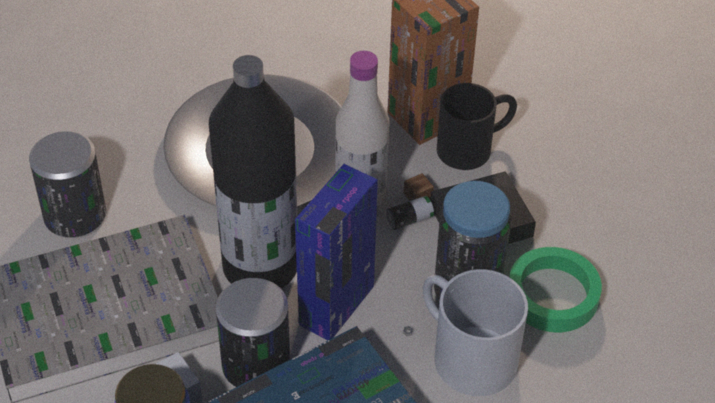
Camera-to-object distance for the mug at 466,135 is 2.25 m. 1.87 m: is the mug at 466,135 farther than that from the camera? Yep
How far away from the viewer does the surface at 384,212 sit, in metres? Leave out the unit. 2.25
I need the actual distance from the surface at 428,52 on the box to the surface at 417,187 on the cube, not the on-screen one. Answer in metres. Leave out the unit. 0.22
